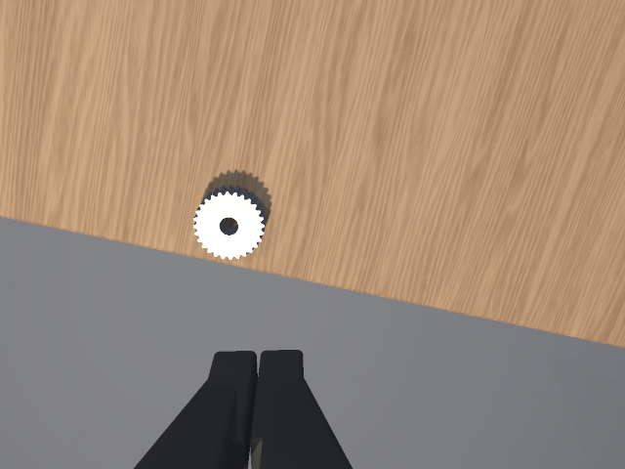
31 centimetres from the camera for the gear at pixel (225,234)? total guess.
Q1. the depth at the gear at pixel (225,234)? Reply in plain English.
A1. Roughly 36.1 centimetres.

